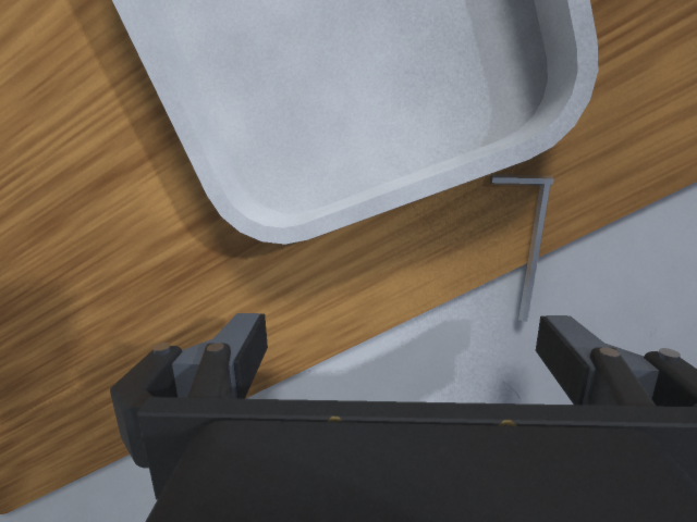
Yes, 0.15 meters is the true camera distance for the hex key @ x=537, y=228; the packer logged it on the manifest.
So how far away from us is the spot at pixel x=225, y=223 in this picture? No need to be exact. Depth: 0.16 meters.
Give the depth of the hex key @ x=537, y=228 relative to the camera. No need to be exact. The answer is 0.15 meters.
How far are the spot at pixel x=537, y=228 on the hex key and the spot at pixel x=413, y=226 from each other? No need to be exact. It comes to 0.04 meters.
